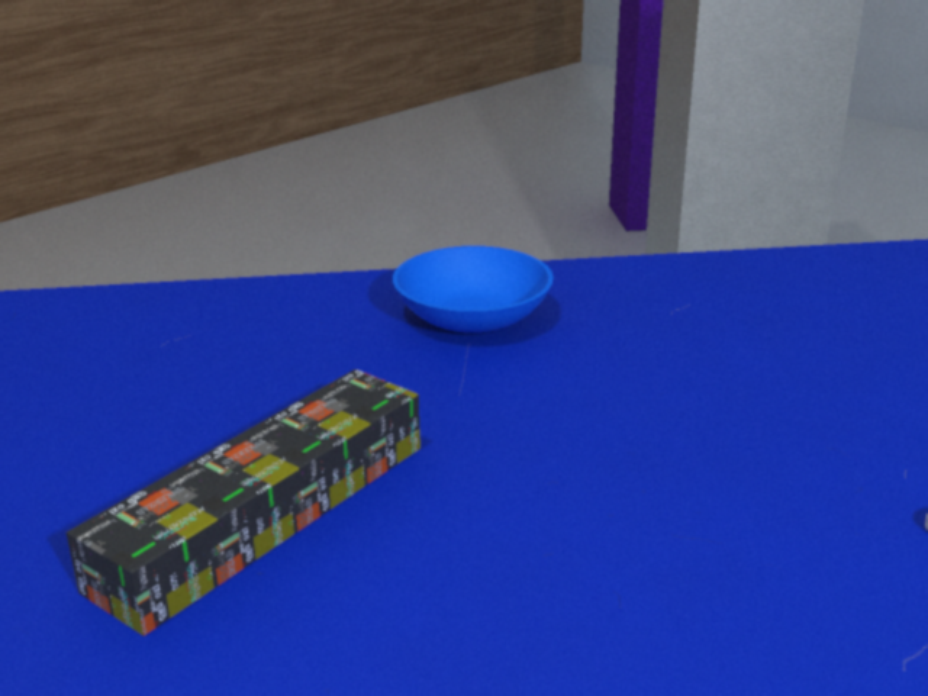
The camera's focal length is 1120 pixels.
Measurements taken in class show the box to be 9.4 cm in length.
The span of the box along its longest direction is 9.4 cm.
